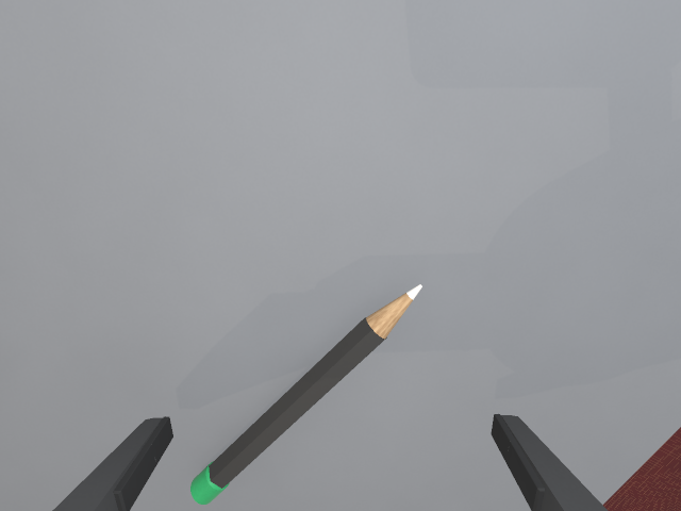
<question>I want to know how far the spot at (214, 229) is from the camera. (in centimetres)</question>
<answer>around 10.3 cm</answer>
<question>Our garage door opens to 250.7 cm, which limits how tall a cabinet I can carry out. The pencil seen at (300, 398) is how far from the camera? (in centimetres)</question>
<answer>around 11 cm</answer>
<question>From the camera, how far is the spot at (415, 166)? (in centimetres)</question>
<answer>around 9.9 cm</answer>
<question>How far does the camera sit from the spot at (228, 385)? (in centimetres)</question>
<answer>around 11.9 cm</answer>
